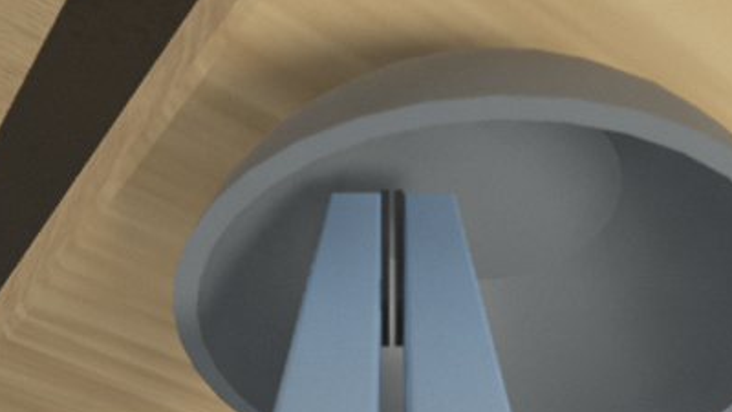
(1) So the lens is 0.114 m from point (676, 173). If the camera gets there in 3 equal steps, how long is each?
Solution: 0.038 m.
